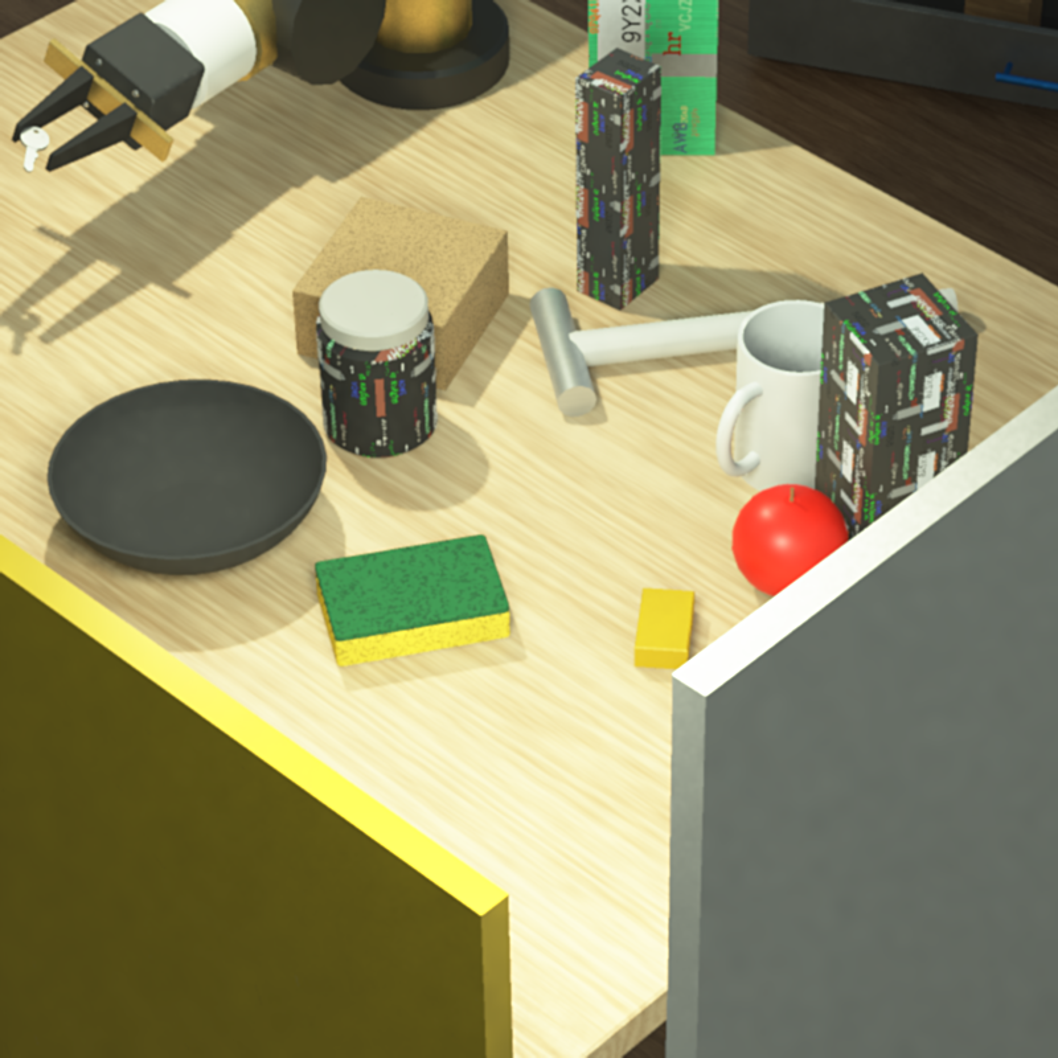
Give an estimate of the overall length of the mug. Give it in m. 0.12 metres
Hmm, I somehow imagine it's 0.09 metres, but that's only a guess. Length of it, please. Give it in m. 0.12 metres
